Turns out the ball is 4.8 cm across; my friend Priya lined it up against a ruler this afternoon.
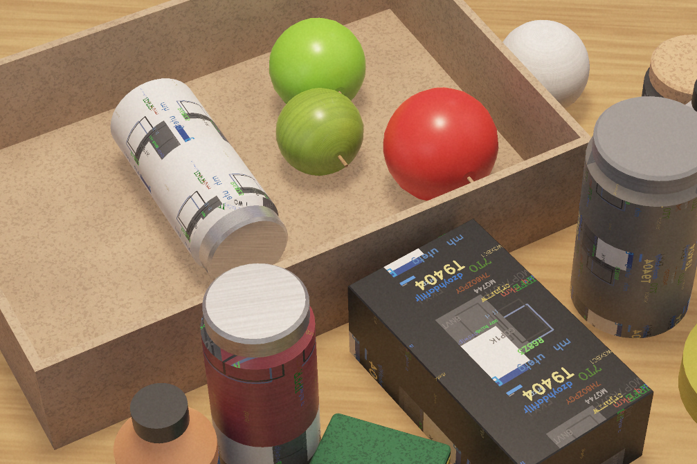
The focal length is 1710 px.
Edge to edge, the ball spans 4.8 cm.
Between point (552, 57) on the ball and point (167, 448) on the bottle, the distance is 33.6 cm.
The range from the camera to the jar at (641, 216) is 78.6 cm.
